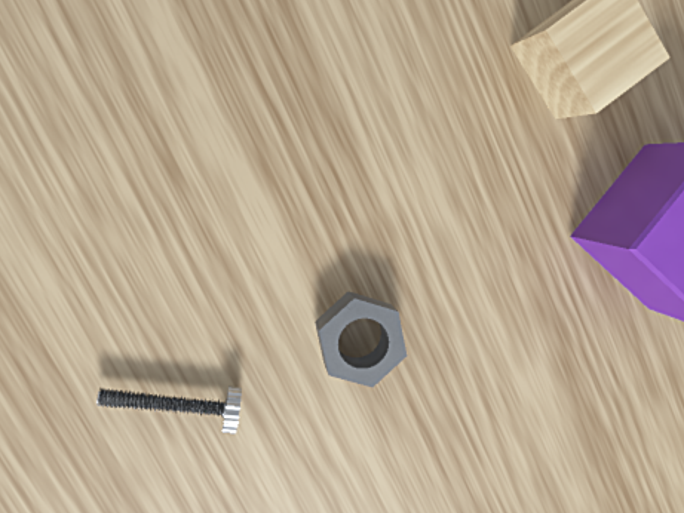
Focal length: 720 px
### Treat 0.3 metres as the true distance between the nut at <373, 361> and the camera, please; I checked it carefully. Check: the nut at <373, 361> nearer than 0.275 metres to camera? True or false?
False

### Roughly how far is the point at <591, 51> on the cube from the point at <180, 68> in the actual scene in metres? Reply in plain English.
0.159 metres

